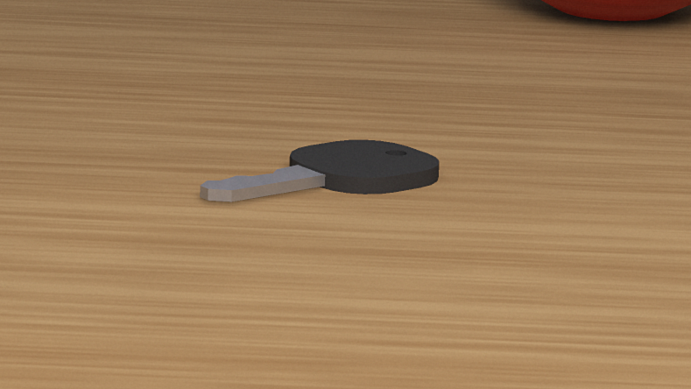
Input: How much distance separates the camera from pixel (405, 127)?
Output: 0.525 m.
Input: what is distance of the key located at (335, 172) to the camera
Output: 0.478 m.
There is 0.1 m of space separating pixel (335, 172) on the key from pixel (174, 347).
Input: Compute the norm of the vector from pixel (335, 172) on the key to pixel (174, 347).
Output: 0.1 m.
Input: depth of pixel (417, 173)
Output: 0.512 m.
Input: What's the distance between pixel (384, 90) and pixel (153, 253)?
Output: 0.137 m.
